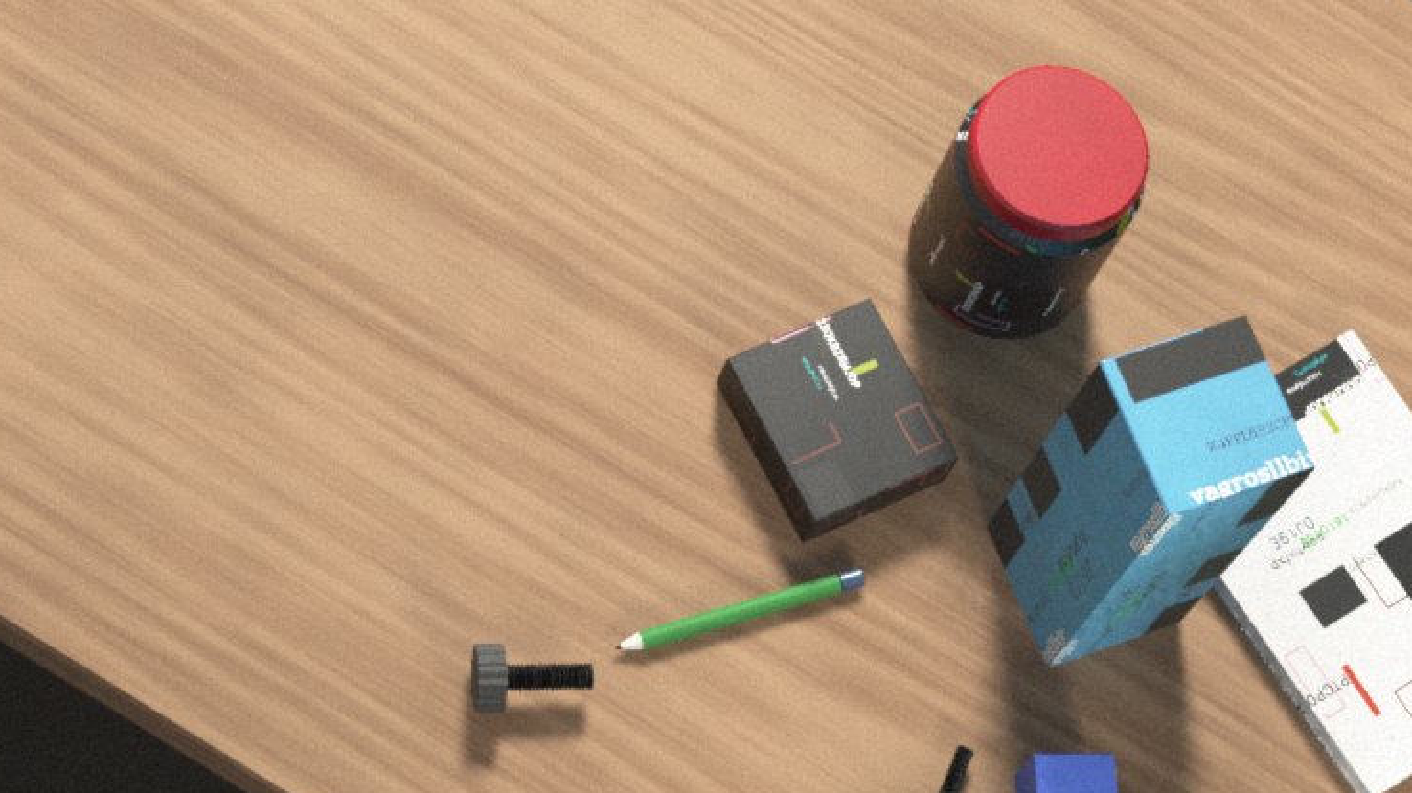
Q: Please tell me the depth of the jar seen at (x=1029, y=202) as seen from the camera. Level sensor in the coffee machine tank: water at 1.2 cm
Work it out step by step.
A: Real size ≈ 8.1 cm
Endpoints: (947, 153), (1110, 251)
Size in pixels = sqrt((1110 - 947)^2 + (251 - 153)^2) = 190 px
Focal length ≈ 3830 px
Depth = focal length * real size / size in pixels = 3830 * 8.1 / 190 = 163.3 cm
